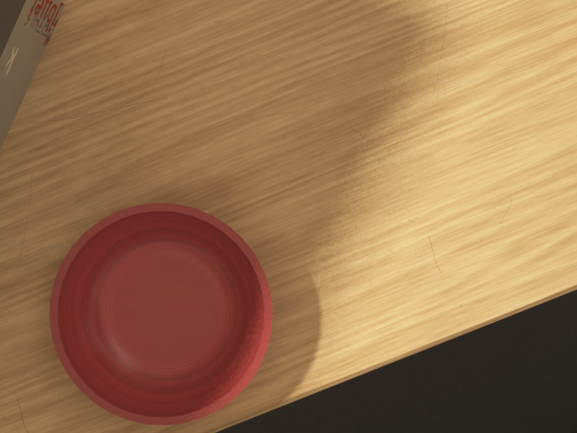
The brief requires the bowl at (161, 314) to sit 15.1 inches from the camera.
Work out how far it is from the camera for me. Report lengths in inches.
16.7 inches

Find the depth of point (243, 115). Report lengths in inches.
16.7 inches

